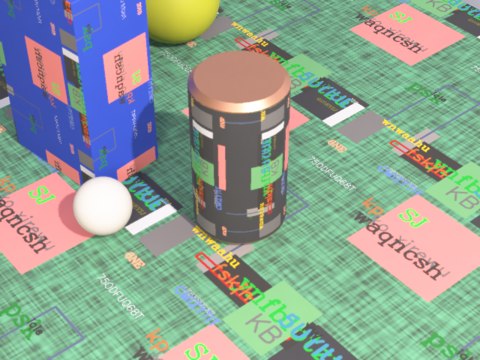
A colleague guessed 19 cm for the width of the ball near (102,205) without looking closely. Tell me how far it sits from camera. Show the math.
True span ~ 4.0 cm
Opposite edges: (82, 226), (123, 185)
Span in pixels = sqrt((123 - 82)**2 + (226 - 185)**2) = 58 px
Focal length ~ 940 px
Depth = focal length * true span / span in pixels = 940 * 4.0 / 58 = 64.8 cm
